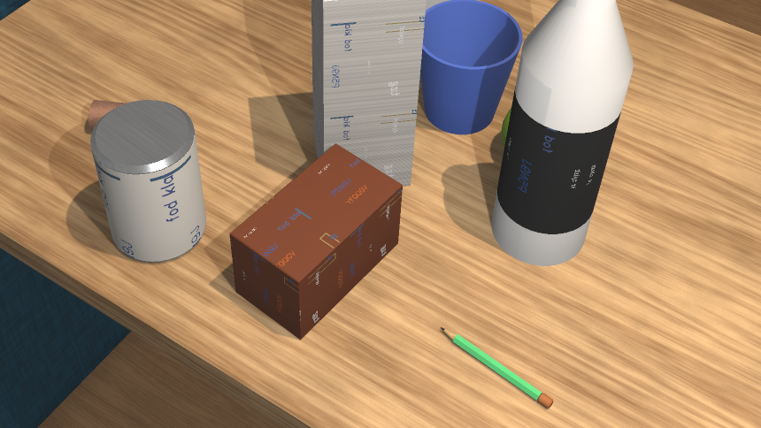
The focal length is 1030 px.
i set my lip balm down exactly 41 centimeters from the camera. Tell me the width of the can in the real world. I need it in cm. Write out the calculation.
Distance from the camera ≈ 74.6 cm
Endpoints: (101, 189), (199, 172)
Apparent size = √((199 − 101)² + (189 − 172)²) = 99 px
Real size = distance from the camera × apparent size ÷ focal length = 74.6 × 99 ÷ 1030 = 7.2 cm
